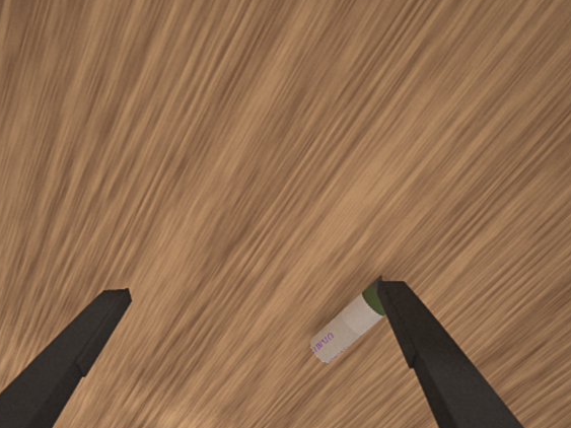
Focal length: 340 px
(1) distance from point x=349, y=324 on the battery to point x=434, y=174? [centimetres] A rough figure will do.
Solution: 8 cm
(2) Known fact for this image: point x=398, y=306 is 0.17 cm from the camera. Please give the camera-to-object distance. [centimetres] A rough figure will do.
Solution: That 0.17 cm doesn't fit this picture. I'd estimate 9 cm.
